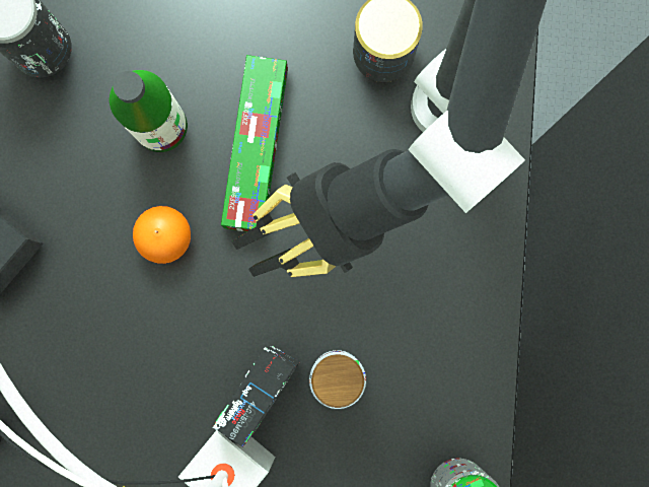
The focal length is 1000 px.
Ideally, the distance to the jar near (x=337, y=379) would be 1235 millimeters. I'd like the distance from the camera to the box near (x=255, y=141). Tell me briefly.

Roughly 1153 millimeters from the viewpoint.

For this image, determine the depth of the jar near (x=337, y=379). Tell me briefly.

Estimated at 1045 millimeters.

